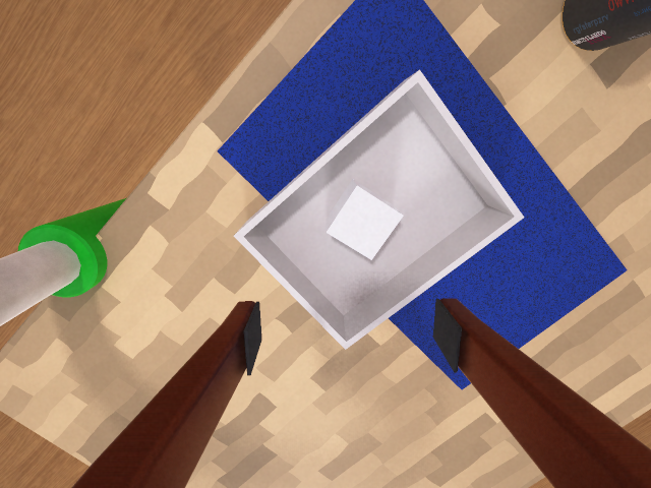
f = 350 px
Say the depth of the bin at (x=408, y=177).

39 centimetres.

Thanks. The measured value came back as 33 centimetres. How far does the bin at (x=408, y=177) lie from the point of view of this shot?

33 centimetres.

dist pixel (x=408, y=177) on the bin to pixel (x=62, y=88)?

106.3 centimetres.

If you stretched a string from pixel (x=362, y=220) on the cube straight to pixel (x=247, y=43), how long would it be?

83.5 centimetres.

